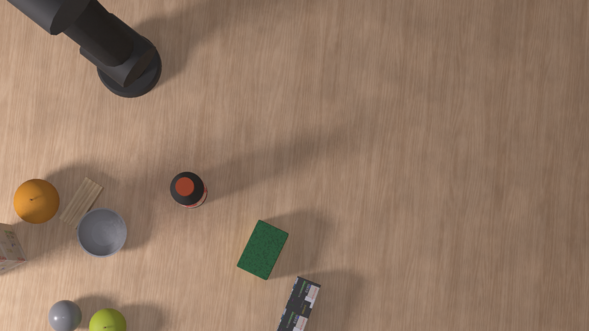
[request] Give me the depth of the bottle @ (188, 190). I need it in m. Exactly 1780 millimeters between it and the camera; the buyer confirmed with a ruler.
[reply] 1.78m
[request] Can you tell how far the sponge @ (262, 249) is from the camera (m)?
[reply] about 1.86m
